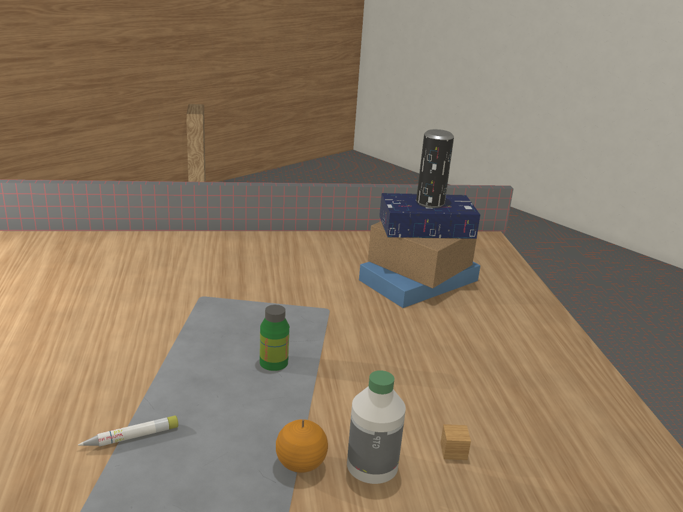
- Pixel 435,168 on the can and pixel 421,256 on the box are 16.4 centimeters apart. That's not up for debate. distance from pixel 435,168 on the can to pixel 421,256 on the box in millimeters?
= 164
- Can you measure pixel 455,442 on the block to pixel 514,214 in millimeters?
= 3394
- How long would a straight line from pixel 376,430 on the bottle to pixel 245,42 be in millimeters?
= 3622
